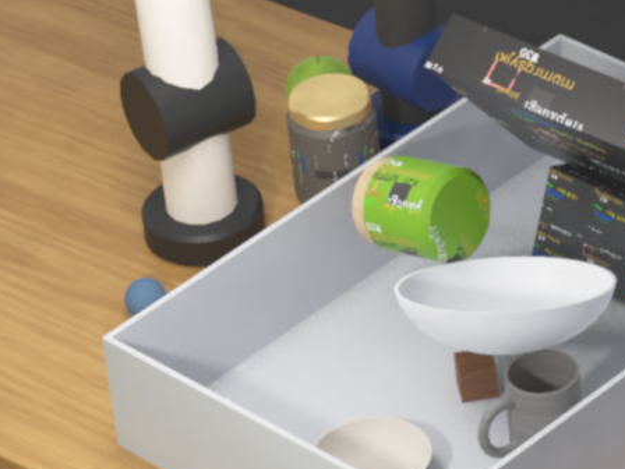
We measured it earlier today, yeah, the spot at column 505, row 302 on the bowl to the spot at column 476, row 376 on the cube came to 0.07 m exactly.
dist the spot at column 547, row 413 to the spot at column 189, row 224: 0.47 m.
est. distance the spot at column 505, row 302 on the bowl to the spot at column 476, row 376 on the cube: 0.07 m.
